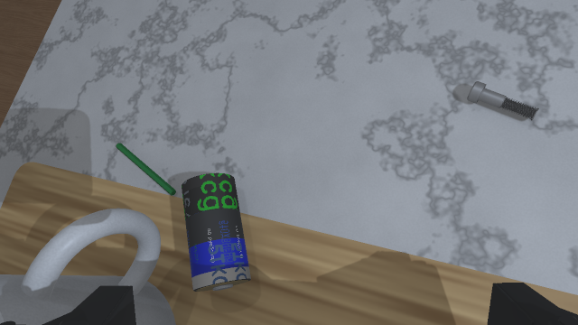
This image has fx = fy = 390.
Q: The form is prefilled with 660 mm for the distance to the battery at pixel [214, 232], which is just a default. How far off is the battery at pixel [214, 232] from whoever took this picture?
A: 171 mm or so.
